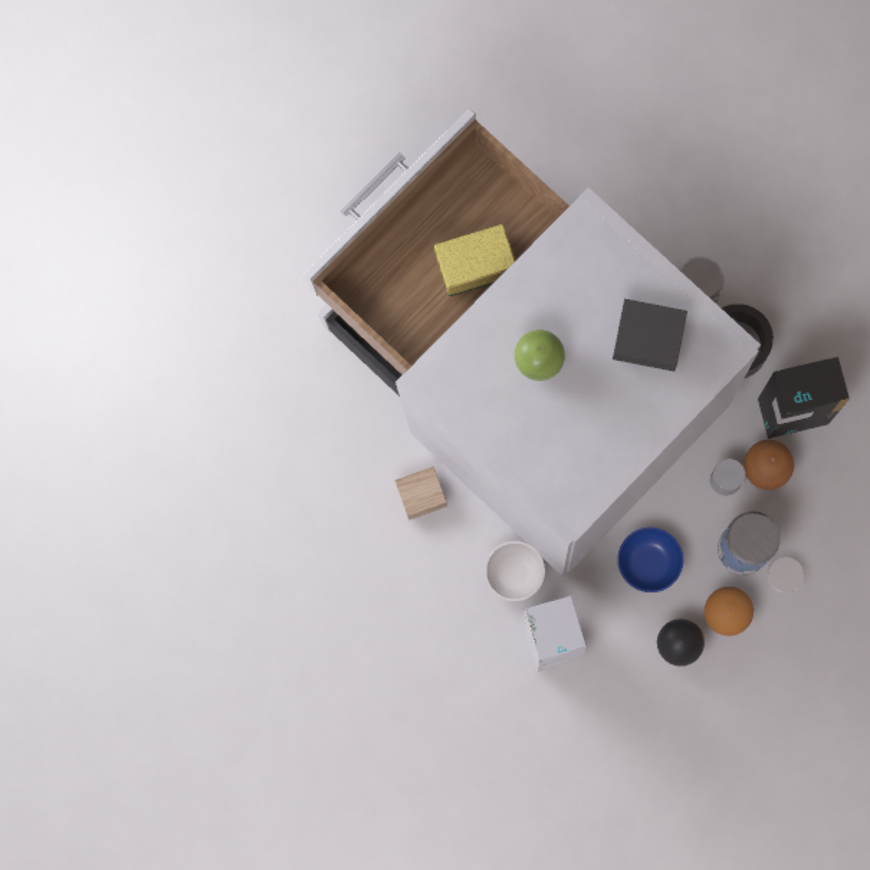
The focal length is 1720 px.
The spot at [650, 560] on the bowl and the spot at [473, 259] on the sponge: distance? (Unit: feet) 1.7 feet
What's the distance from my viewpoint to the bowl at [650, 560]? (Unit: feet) 8 feet
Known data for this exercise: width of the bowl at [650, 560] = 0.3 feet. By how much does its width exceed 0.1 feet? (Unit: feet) 0.2 feet
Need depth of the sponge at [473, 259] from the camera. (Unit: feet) 7.4 feet
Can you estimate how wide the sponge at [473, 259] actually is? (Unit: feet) 0.3 feet
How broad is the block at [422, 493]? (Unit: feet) 0.2 feet
